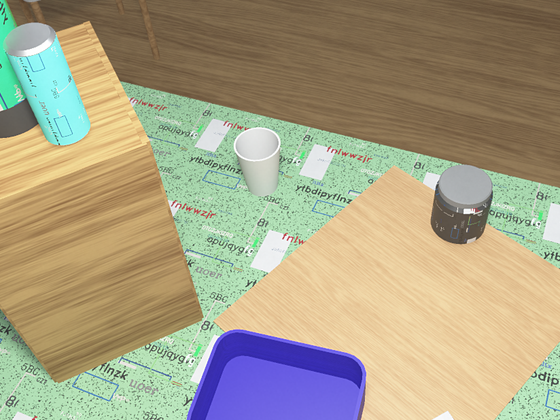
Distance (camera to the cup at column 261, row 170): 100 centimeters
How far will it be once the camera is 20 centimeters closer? 80 centimeters
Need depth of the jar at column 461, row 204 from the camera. 90.6 centimeters
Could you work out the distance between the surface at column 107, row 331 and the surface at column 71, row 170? 27.1 centimeters
